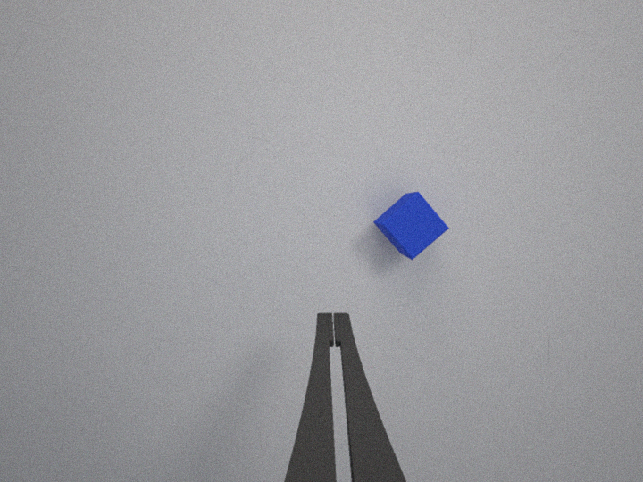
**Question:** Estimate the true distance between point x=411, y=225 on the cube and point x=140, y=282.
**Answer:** 198mm.

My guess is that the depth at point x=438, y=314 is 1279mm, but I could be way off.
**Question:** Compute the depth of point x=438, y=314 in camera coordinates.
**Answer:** 240mm.

